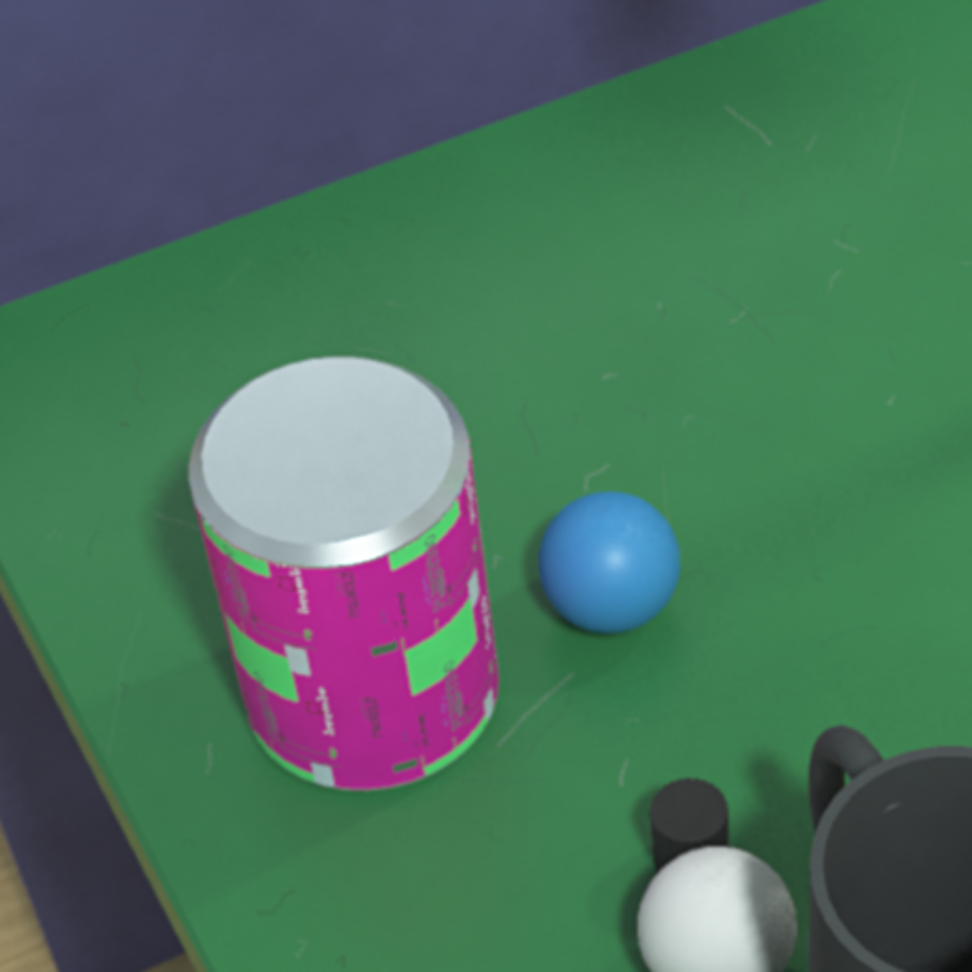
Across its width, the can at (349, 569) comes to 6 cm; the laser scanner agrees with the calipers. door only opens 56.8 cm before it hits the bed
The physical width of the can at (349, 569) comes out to 6 cm.
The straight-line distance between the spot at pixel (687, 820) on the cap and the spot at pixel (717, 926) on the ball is 3.9 cm.
